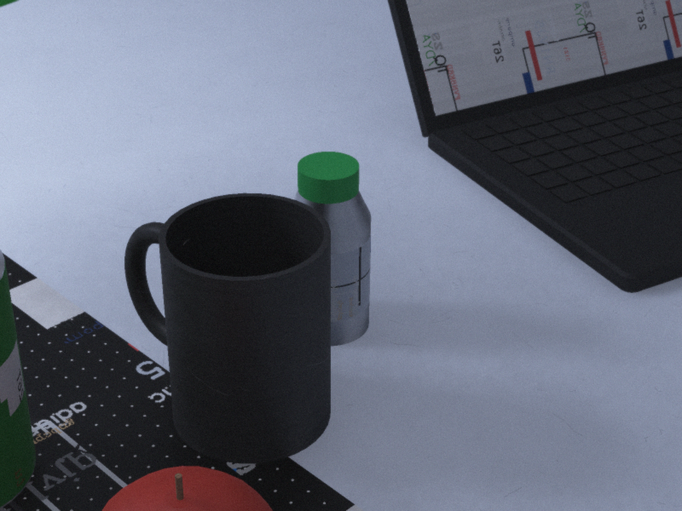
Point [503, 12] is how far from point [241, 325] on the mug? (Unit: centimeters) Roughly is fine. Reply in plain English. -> Approximately 41 cm.
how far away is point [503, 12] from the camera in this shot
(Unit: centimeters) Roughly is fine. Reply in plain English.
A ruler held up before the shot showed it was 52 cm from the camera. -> The depth is 52 cm.
